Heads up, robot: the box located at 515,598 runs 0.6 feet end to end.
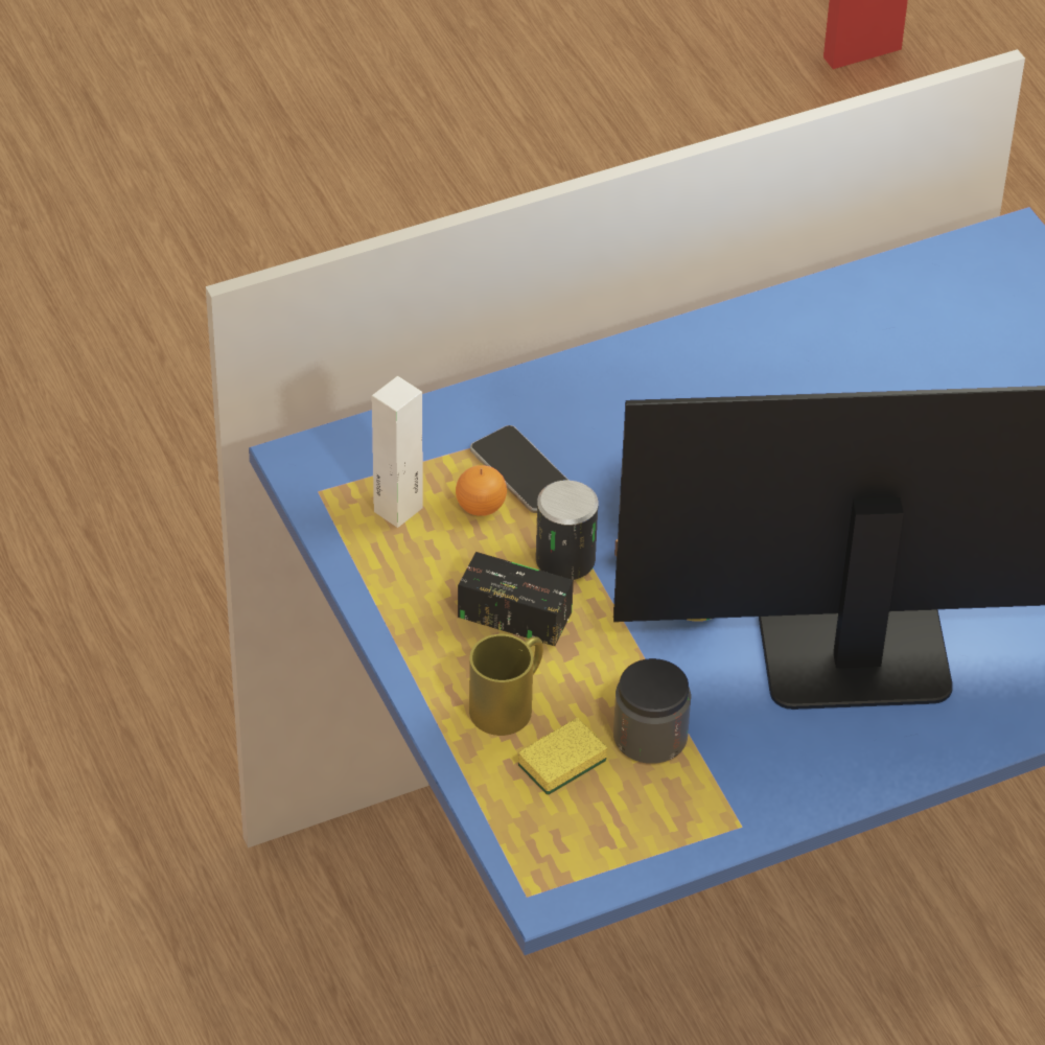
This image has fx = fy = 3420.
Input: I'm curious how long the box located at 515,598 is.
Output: 0.6 feet end to end.
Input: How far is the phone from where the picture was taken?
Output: Depth: 18.7 feet.
